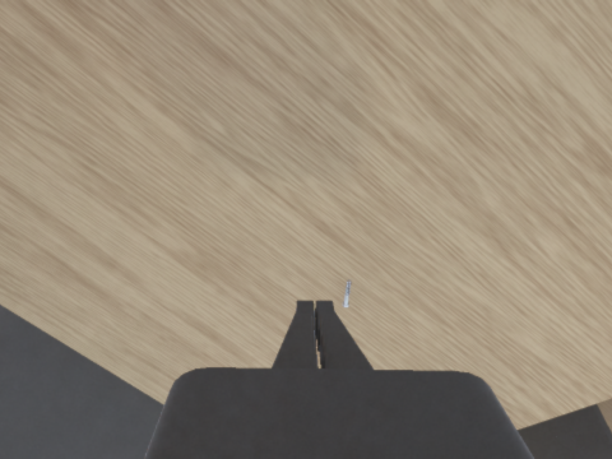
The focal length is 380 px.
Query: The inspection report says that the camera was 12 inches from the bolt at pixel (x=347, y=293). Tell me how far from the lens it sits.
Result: 12 inches
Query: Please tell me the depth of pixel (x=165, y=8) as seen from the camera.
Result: 8.5 inches
